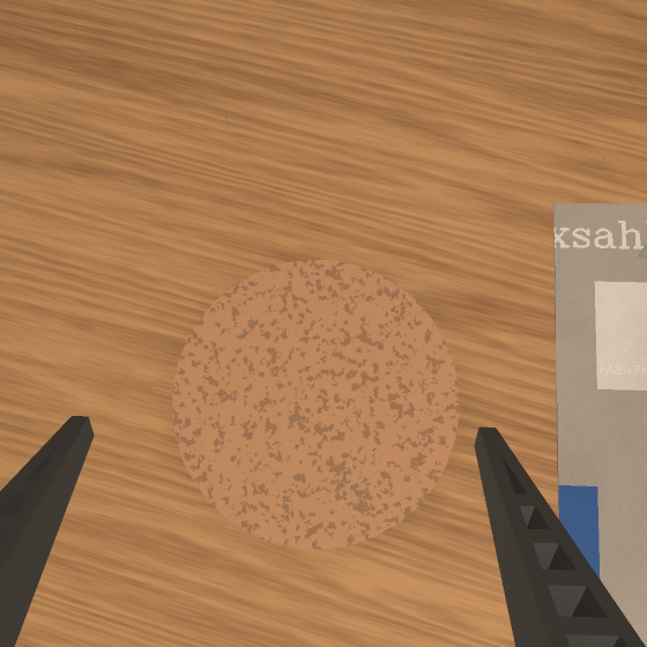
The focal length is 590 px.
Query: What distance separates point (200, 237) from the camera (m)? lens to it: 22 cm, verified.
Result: 0.22 metres.
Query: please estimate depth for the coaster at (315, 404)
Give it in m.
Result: Around 0.207 metres.
